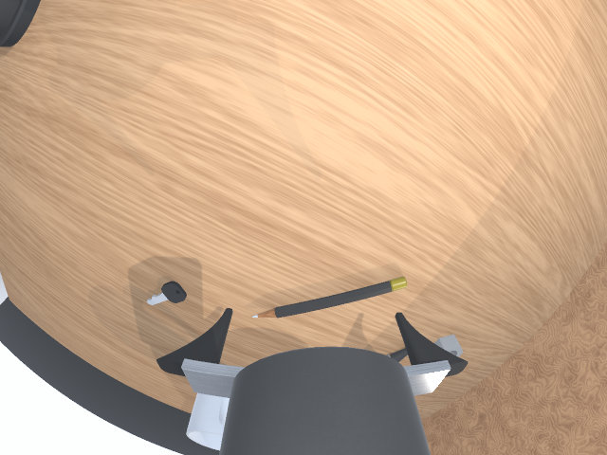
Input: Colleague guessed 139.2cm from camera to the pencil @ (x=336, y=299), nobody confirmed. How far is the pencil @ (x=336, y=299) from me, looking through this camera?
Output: approx. 19.4cm
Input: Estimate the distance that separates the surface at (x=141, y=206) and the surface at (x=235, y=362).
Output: approx. 18.5cm
